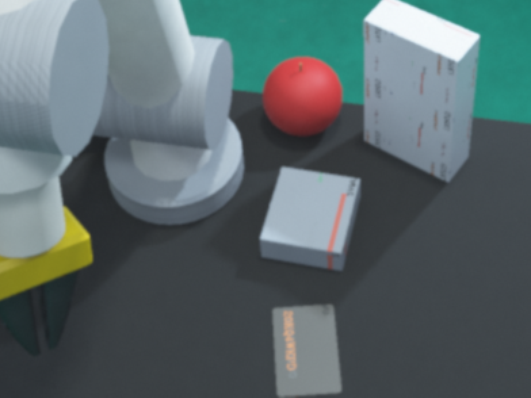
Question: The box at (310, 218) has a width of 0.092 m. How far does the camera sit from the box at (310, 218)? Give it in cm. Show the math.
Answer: Physical size ≈ 9.2 cm, as given
Edge pixels: (268, 210), (353, 225)
Size in pixels = √((353 - 268)² + (225 - 210)²) = 86 px
Focal length ≈ 1160 px
Depth = focal length × physical size / size in pixels = 1160 × 9.2 / 86 = 124.1 cm
